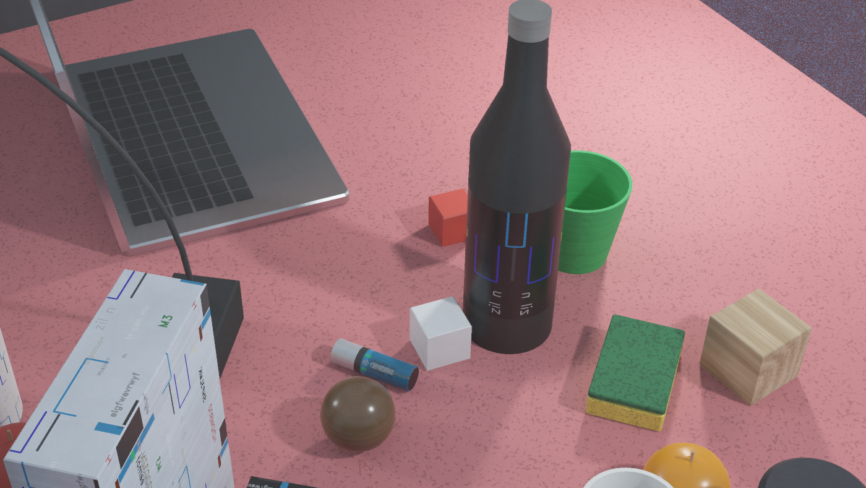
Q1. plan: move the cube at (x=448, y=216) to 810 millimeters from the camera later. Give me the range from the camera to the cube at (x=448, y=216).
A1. Estimated at 1125 millimeters.

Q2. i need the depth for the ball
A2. The camera is 929 millimeters from the ball.

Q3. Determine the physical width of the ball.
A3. 55 millimeters or so.

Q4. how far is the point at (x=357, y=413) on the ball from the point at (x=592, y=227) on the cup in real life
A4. Estimated: 277 millimeters.

